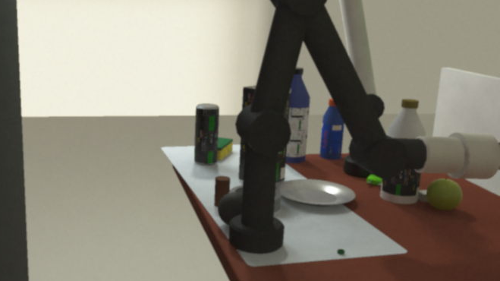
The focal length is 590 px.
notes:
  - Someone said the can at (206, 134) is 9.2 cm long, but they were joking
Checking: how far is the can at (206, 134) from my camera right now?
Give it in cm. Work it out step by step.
Physical size ≈ 13.9 cm
Edges: (205, 165), (207, 103)
Apparent size = √((207 - 205)² + (165 - 103)²) = 62 px
Depth = focal length × physical size / apparent size = 590 × 13.9 / 62 = 132.3 cm
